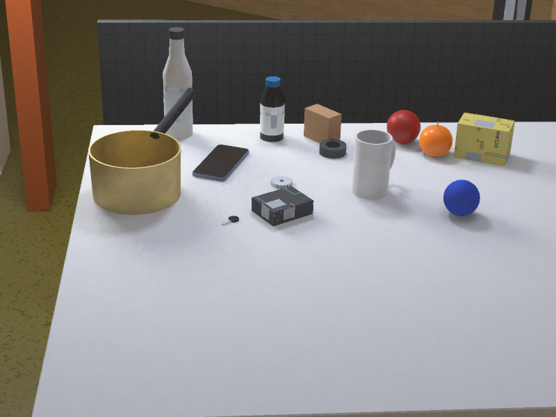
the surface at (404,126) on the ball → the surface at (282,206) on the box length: 0.41 metres
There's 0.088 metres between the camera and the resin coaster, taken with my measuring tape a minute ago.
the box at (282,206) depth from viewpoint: 1.84 metres
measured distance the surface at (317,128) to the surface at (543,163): 0.47 metres
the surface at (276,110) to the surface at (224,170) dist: 0.2 metres
